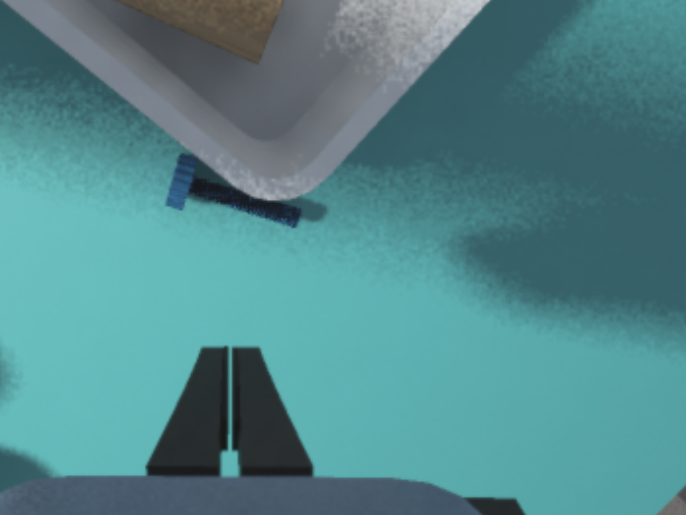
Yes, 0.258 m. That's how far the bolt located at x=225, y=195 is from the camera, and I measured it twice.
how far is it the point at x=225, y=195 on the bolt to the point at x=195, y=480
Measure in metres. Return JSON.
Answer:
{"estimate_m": 0.189}
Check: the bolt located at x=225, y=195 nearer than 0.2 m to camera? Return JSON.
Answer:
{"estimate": false}
